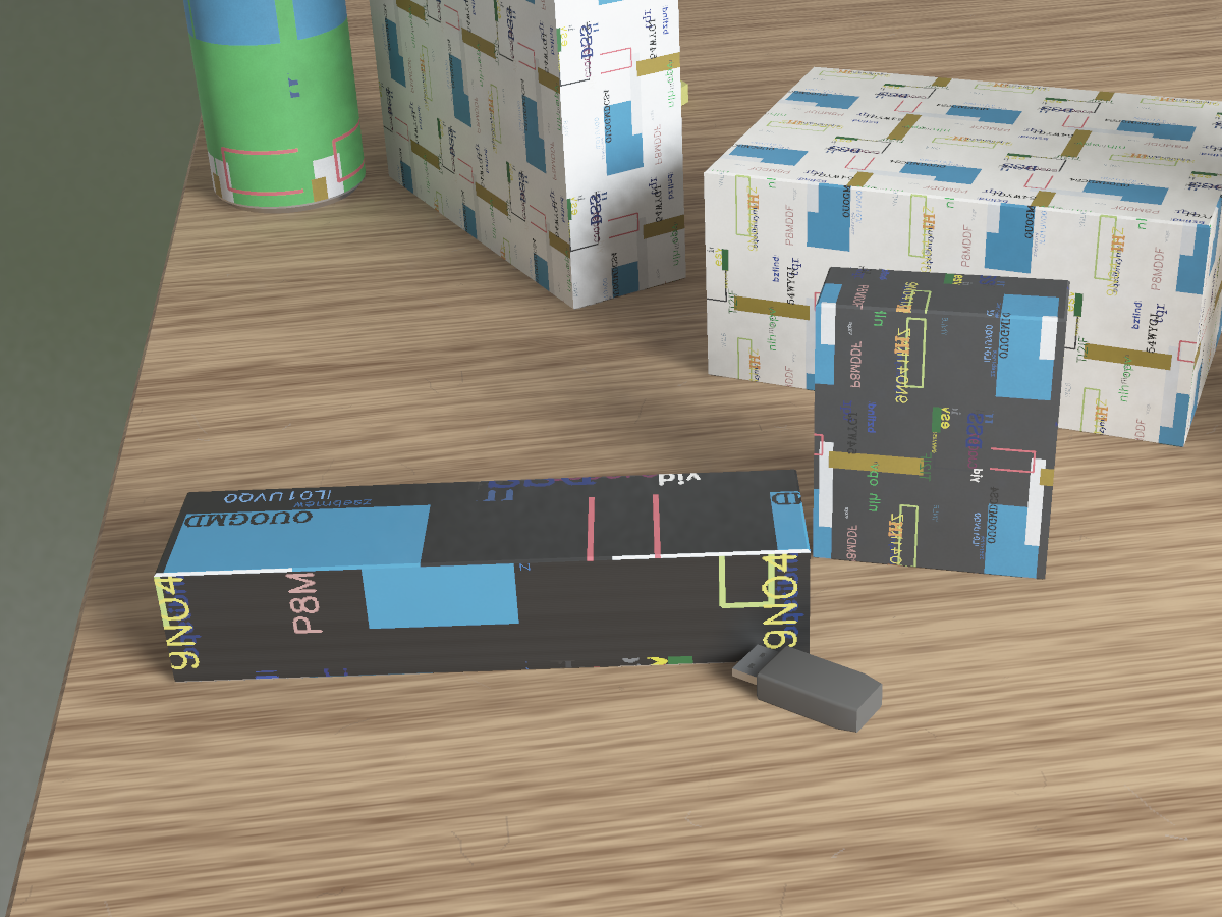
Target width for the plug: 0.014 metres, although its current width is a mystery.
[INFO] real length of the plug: 0.042 metres.
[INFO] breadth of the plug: 0.018 metres.
